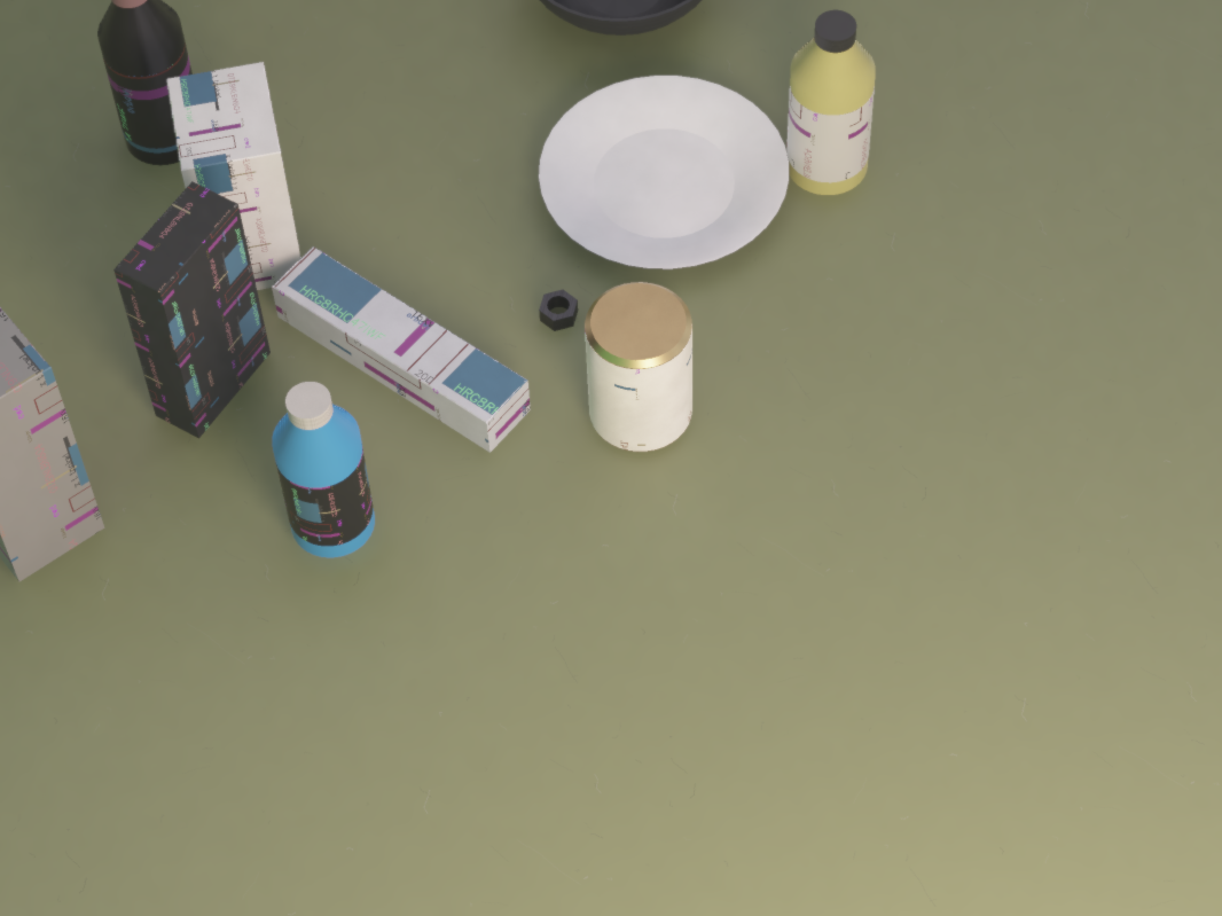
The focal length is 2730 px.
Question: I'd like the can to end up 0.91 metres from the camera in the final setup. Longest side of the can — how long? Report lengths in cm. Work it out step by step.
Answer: Distance ≈ 191.0 cm
Endpoints: (638, 282), (638, 451)
Size in pixels = 451 - 282 = 169 px
Real size = distance * size in pixels / focal length = 191.0 * 169 / 2730 = 11.8 cm
